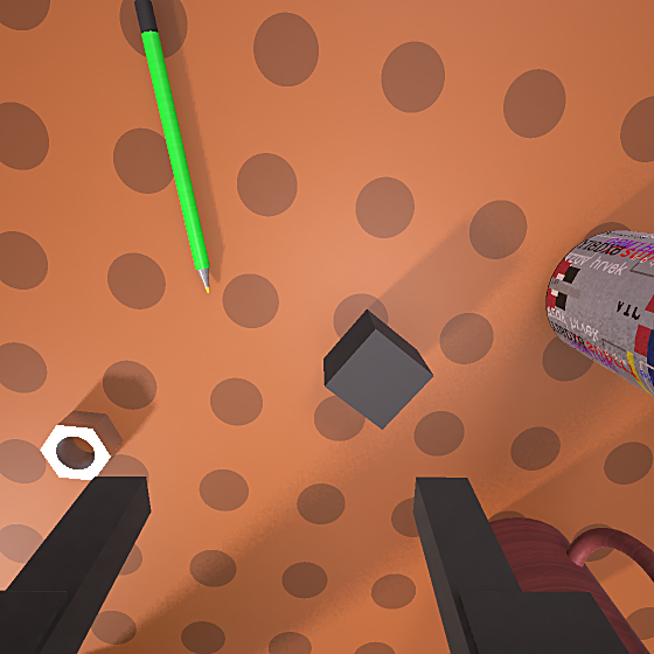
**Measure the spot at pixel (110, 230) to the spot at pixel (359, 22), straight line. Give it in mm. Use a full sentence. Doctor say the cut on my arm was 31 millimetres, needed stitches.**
The 3D distance between the spot at pixel (110, 230) and the spot at pixel (359, 22) comes to 154 millimetres.

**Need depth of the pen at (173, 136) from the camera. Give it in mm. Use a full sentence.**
Along the camera's viewing axis, the pen at (173, 136) is 206 millimetres out.

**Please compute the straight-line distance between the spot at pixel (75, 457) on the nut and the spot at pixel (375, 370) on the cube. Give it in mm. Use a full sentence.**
A string stretched from the spot at pixel (75, 457) on the nut to the spot at pixel (375, 370) on the cube would measure 179 millimetres.

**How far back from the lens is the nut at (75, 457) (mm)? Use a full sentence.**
Seen from the camera, the nut at (75, 457) lies at a depth of 252 millimetres.

